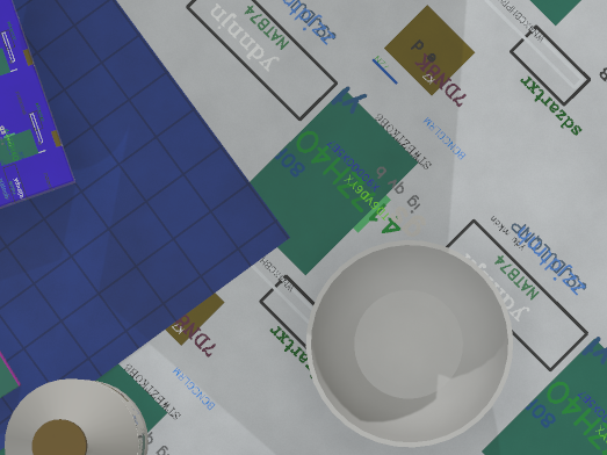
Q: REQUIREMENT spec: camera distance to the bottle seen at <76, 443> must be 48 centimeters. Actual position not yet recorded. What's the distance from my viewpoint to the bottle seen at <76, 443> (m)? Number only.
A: 2.62
